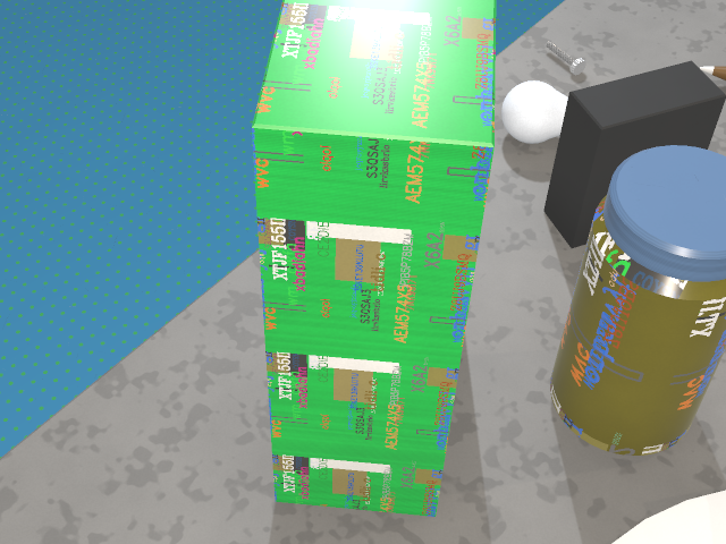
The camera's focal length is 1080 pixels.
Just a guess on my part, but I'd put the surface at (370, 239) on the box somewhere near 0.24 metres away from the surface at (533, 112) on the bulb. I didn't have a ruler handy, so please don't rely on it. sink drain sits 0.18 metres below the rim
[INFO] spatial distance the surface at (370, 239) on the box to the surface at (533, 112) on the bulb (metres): 0.27
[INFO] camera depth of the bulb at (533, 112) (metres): 0.55
